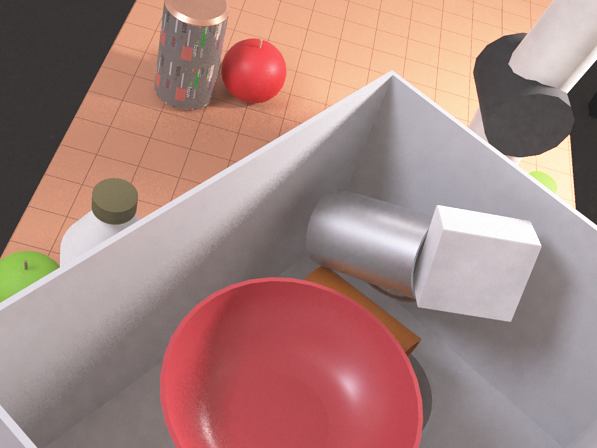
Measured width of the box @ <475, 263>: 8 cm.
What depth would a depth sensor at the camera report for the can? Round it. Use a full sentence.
Relative to the camera, the can sits at a depth of 84 cm.
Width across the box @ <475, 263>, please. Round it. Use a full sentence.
The true width of the box @ <475, 263> is 8 cm.
